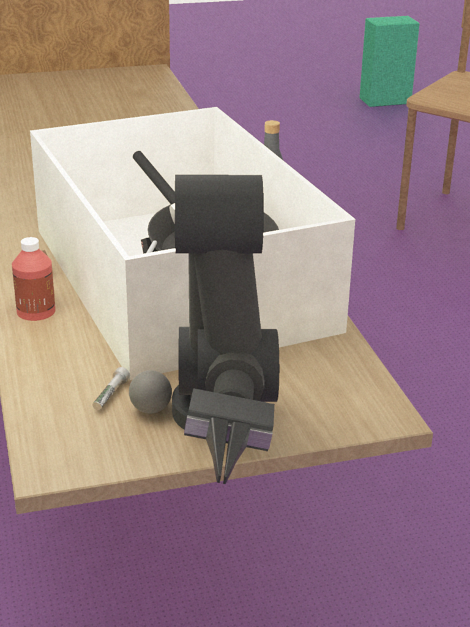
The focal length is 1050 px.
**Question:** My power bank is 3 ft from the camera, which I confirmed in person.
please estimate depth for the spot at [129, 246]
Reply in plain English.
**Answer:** It's roughly 7 ft from the lens.

